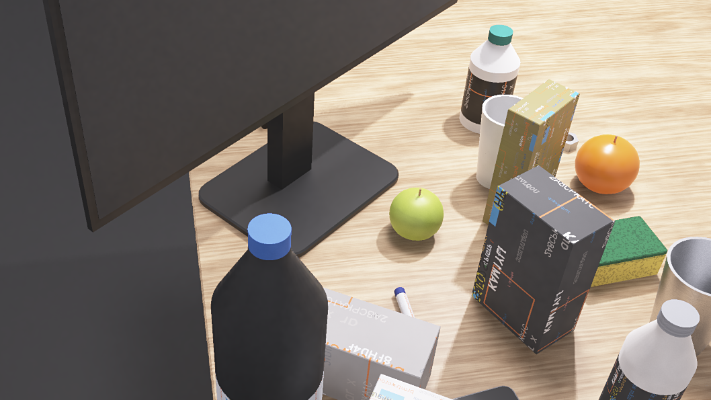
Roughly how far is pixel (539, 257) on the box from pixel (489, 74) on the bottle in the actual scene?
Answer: about 352 mm
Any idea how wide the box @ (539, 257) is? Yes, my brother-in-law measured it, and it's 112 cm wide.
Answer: About 112 mm, going by the photo. Is 112 cm a typo?
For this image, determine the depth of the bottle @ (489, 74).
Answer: about 1113 mm
